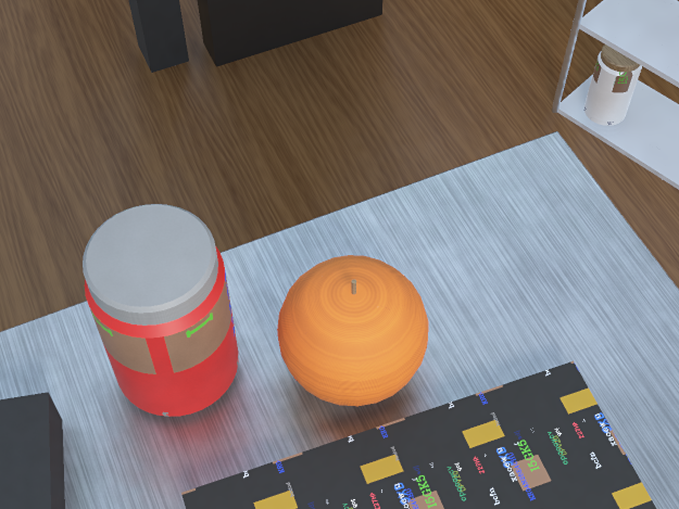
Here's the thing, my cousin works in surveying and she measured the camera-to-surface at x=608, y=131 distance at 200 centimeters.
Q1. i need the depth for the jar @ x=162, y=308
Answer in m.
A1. 0.506 meters

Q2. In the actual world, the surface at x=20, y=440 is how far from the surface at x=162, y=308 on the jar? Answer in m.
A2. 0.122 meters

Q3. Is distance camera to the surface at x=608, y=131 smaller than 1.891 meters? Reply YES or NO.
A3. NO

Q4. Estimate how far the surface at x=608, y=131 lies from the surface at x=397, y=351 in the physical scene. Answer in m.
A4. 1.557 meters

